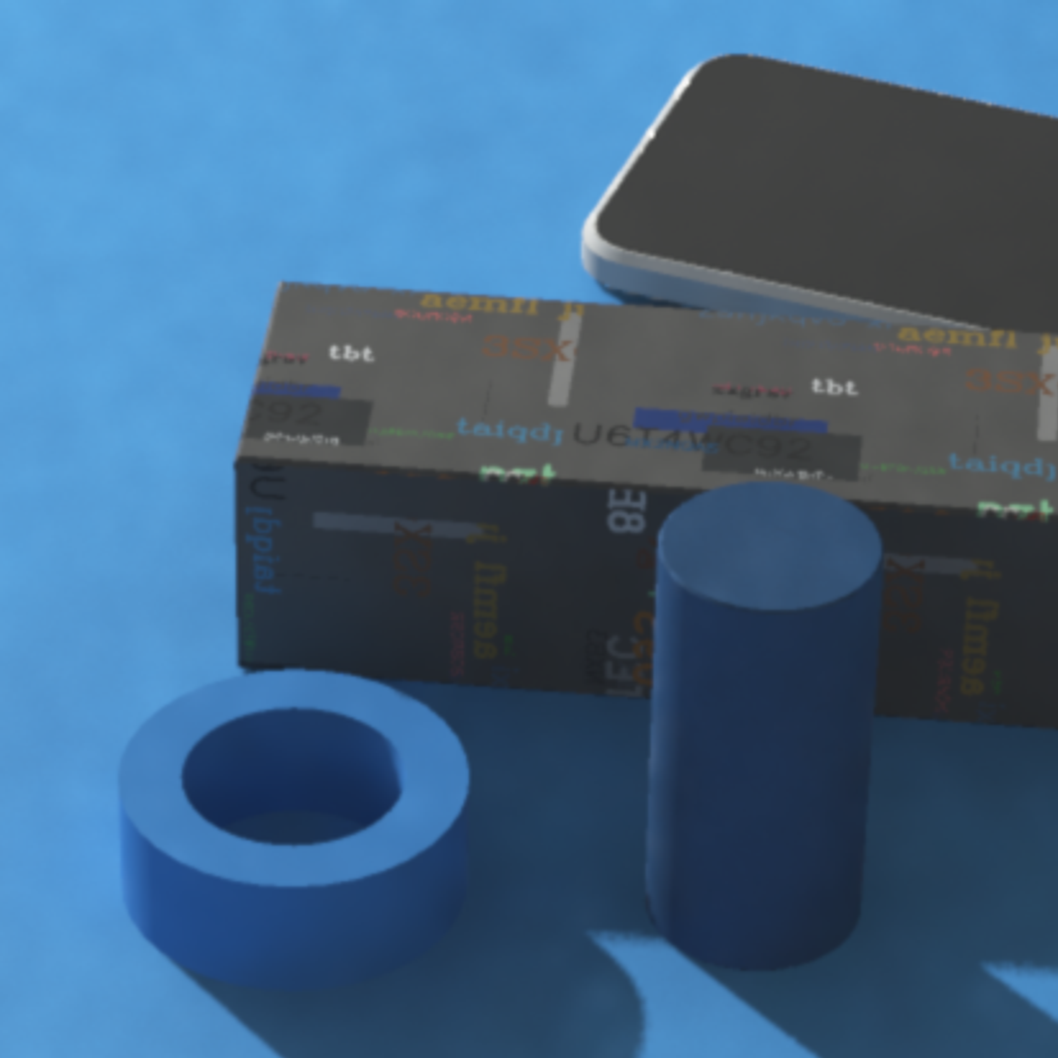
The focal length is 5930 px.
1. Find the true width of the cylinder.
3.1 cm
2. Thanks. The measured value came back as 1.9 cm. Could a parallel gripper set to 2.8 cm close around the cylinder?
yes
